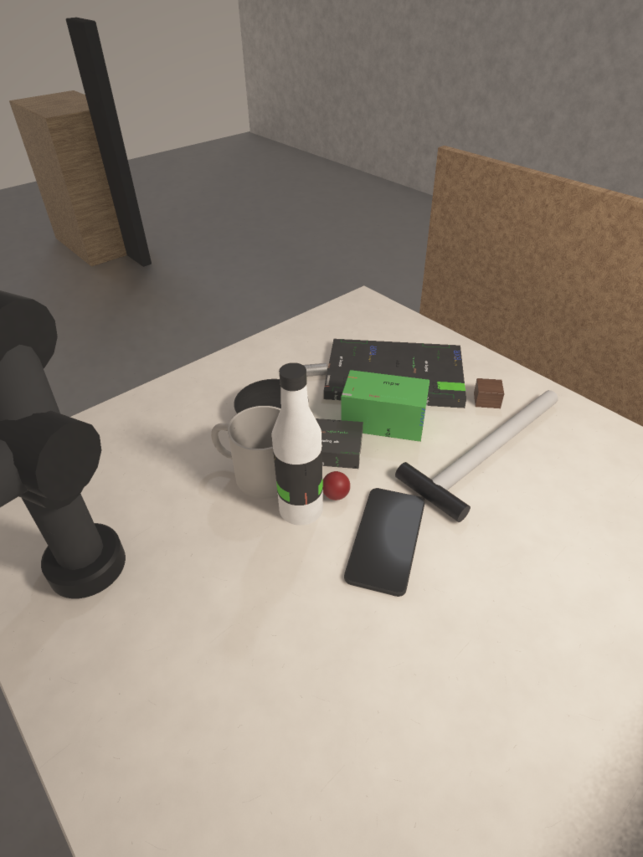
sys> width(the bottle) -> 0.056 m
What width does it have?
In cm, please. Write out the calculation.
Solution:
Actual span = 5.6 cm, as given
No estimate is needed, so the answer is 5.6 cm.
